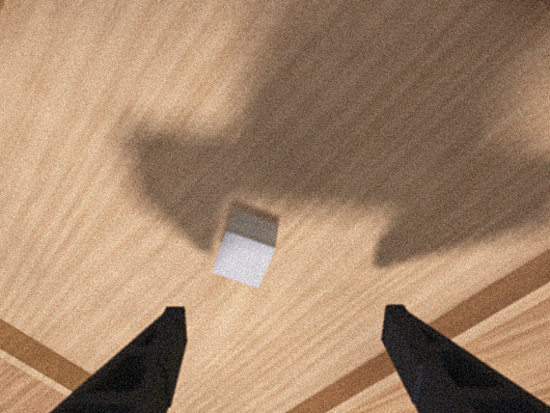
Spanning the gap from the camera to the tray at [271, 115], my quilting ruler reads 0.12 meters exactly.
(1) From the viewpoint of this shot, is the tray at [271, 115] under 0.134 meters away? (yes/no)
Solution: Yes
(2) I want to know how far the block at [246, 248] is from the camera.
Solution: 0.124 meters
